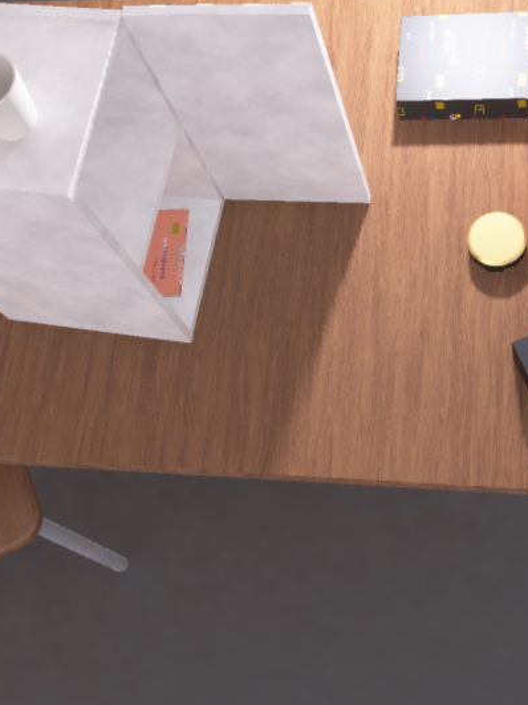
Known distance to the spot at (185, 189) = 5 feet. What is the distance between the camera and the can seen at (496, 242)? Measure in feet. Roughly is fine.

Roughly 5 feet.

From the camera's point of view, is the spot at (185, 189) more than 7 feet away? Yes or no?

No.

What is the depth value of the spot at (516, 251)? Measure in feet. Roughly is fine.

Roughly 5 feet.

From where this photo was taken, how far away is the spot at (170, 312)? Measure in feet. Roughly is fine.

Roughly 5 feet.

